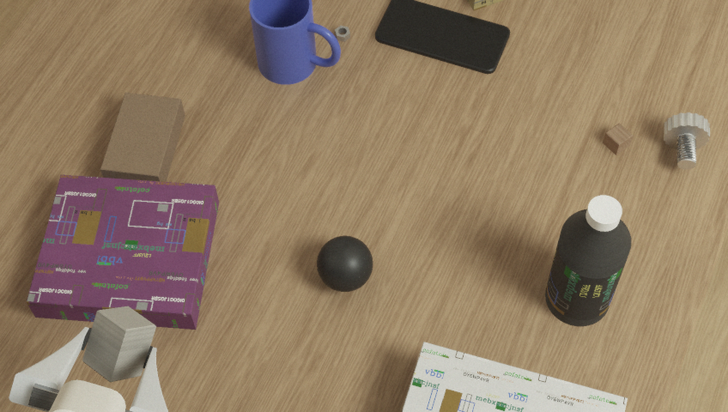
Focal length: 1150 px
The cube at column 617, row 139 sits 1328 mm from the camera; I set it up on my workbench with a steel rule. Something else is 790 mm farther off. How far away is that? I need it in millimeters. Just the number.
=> 2118
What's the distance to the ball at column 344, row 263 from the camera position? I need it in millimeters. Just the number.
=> 1210
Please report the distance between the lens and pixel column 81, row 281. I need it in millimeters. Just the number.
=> 1226
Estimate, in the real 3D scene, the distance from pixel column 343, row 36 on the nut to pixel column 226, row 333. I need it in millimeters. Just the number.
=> 418
